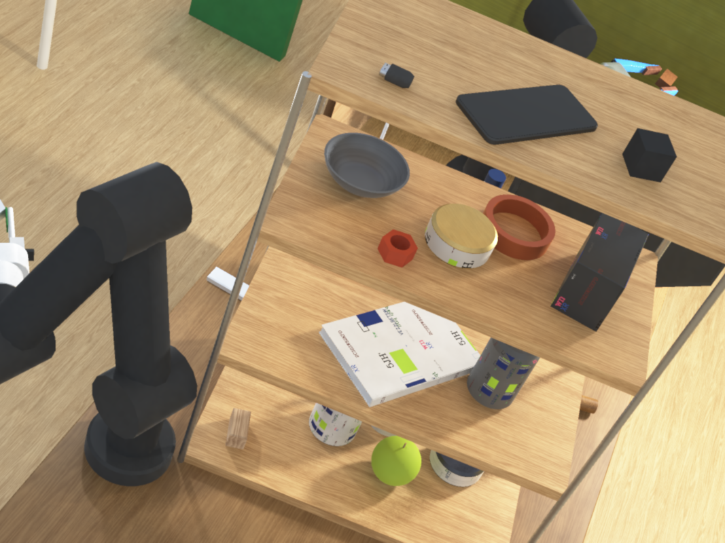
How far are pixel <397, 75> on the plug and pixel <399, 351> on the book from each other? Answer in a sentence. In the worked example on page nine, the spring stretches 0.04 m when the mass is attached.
Pixel <397, 75> on the plug and pixel <399, 351> on the book are 0.47 m apart.
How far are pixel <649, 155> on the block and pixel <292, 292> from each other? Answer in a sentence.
The direct distance between pixel <649, 155> on the block and pixel <292, 292> works out to 0.58 m.
